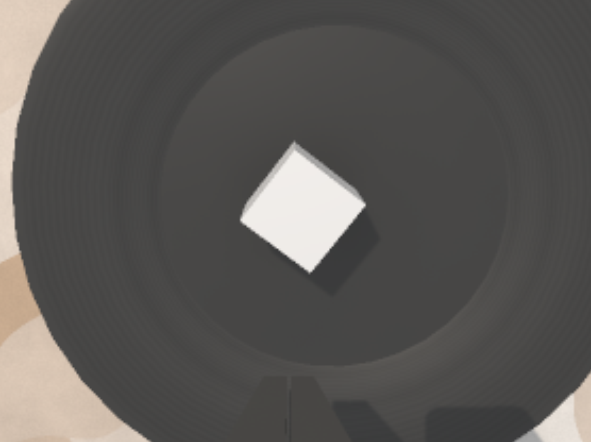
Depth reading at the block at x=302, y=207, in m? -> The camera is 0.164m from the block at x=302, y=207.
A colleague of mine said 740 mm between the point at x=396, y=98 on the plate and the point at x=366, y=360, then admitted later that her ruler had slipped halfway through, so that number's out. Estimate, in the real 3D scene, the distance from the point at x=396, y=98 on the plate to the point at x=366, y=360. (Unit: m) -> My estimate is 0.093m.
